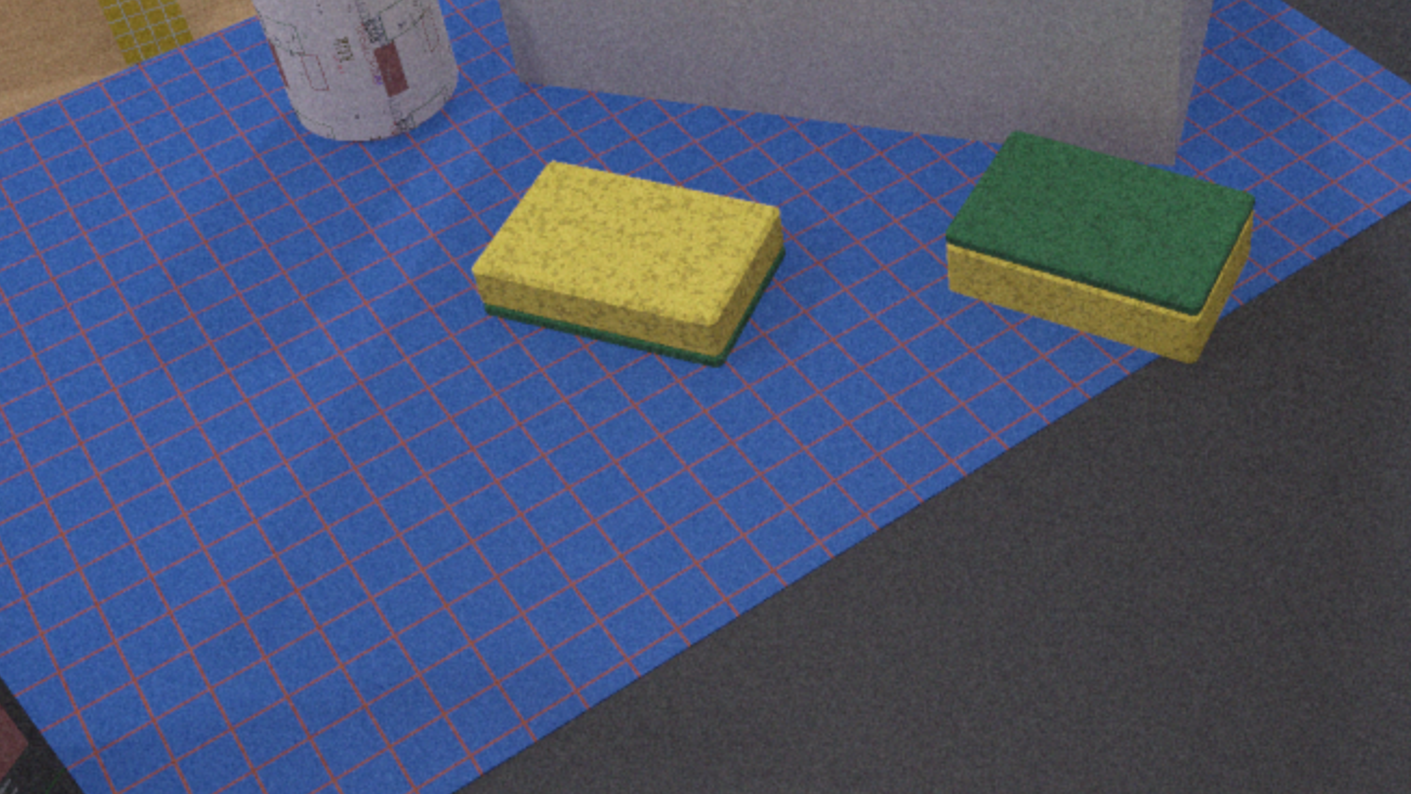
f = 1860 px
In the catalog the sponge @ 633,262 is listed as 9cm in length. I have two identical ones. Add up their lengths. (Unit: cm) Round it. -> 18cm
